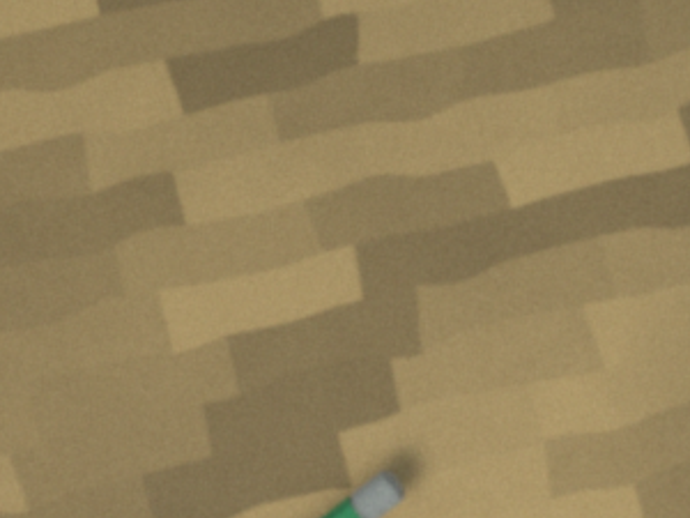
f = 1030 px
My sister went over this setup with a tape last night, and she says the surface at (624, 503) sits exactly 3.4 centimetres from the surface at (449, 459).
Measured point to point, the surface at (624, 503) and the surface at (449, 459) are 3.4 centimetres apart.
